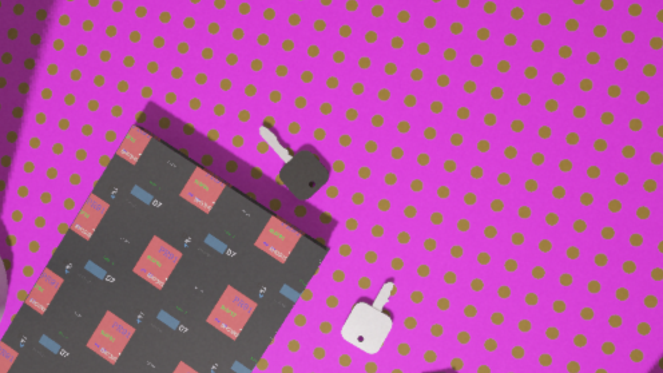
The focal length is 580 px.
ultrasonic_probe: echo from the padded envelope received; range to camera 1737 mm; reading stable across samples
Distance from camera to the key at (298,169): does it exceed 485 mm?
no
